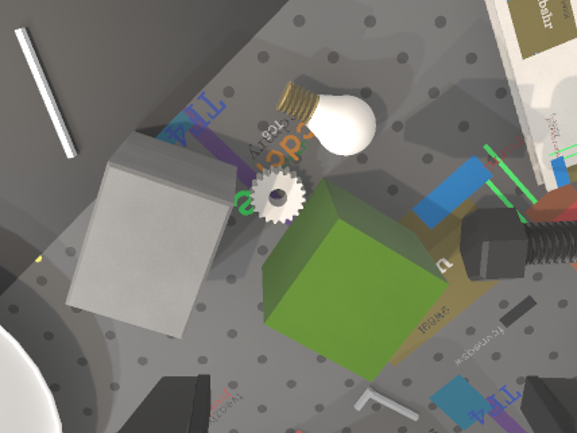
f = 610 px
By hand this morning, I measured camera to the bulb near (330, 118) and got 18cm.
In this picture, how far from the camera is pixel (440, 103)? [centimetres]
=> ~19.7cm
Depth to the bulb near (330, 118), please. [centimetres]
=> 18cm
